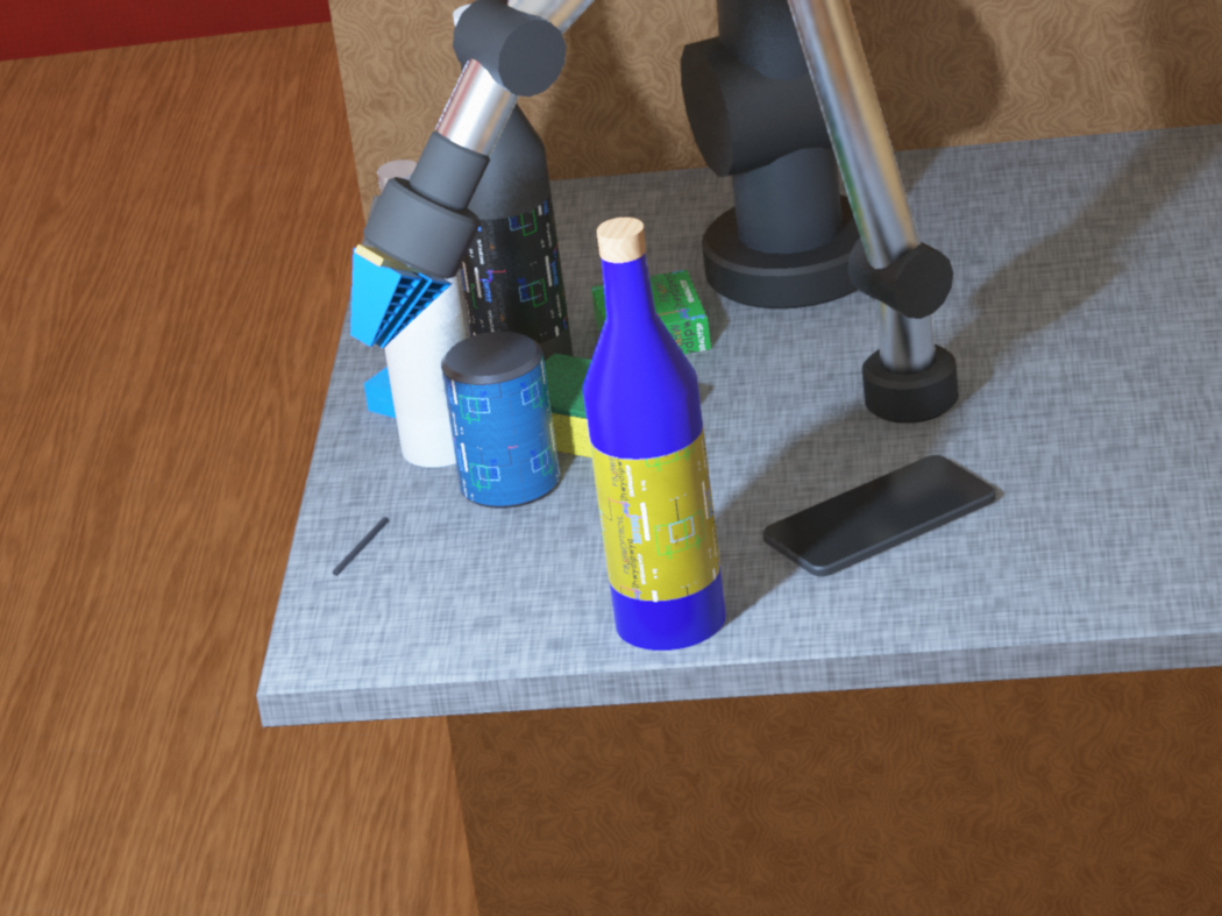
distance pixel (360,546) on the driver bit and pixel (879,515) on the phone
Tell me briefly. approx 0.37 m
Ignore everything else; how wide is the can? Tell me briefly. The can: about 0.07 m.
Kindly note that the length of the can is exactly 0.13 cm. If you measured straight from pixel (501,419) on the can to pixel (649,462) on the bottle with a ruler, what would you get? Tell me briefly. roughly 0.25 m
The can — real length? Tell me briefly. Roughly 0.13 m. The 0.13 cm figure must have the wrong number or unit.
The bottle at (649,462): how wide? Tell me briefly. Close to 0.08 m.
